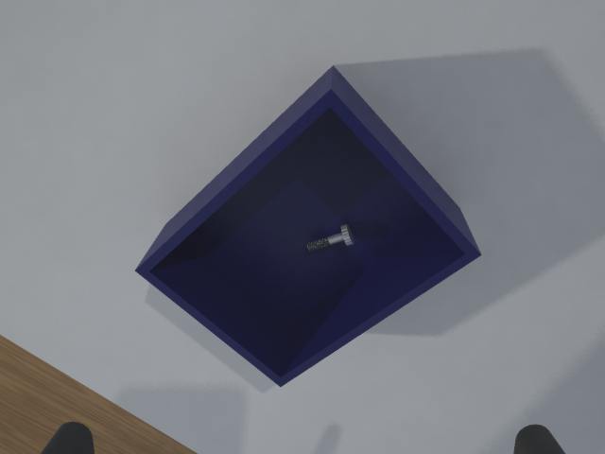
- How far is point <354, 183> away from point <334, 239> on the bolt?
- Around 2.7 cm, point to point.
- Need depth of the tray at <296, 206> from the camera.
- 22.6 cm or so.
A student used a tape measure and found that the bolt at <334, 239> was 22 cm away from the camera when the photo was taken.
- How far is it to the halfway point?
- It works out to 11 cm.
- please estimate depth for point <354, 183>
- 21.4 cm from the camera.
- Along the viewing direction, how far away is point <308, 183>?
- 21.5 cm from the camera.
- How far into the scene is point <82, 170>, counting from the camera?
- 22.3 cm.
